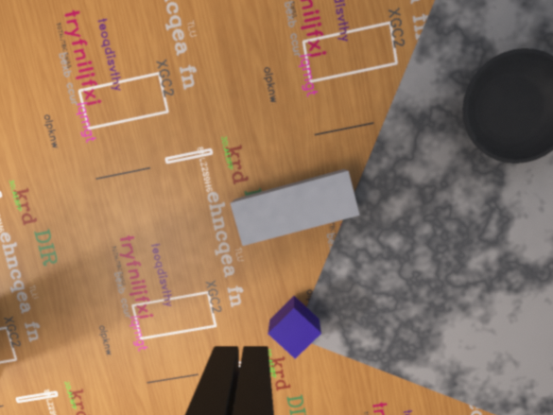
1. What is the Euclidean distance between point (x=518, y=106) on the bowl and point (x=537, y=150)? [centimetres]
4
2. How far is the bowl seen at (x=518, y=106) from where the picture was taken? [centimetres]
35
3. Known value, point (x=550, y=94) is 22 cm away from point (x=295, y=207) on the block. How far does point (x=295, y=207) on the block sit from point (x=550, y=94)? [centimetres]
22
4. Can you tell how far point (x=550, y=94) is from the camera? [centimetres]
35
